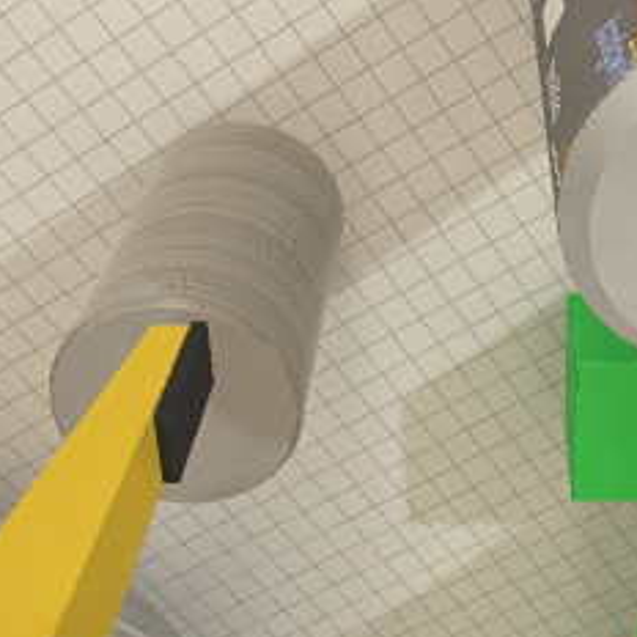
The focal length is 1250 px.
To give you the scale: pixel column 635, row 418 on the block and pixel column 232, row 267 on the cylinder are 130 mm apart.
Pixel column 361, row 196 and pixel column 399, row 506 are 116 mm apart.
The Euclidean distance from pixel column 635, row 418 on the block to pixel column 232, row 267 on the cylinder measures 130 mm.
